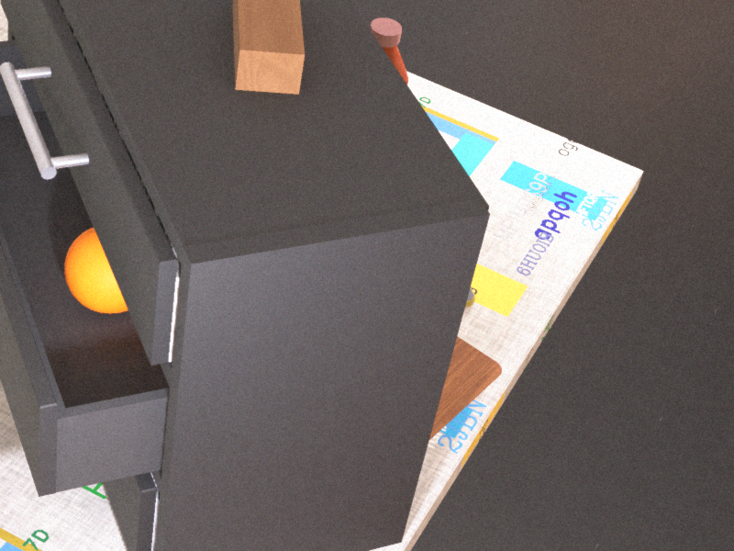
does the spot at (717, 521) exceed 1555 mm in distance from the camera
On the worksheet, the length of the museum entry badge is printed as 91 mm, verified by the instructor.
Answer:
Yes.
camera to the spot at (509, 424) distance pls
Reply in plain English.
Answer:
The distance from the camera to the spot at (509, 424) is 2422 mm.
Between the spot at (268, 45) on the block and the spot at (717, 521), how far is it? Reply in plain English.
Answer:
A straight line from the spot at (268, 45) on the block to the spot at (717, 521) would be 1517 mm long.
